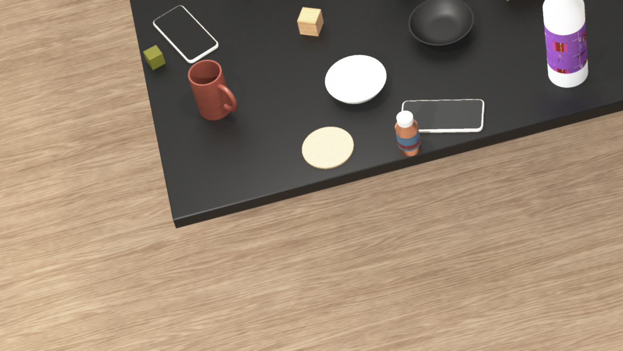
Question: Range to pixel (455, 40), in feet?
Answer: 11.5

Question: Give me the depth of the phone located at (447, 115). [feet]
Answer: 11.1

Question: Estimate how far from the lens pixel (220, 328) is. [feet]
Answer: 13.1

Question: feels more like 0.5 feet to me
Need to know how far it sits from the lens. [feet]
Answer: 13.1

